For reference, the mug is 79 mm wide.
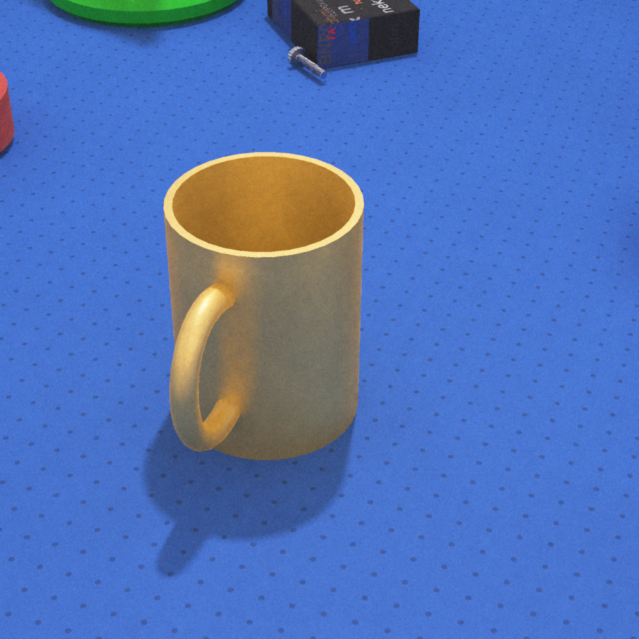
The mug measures 79 mm across.
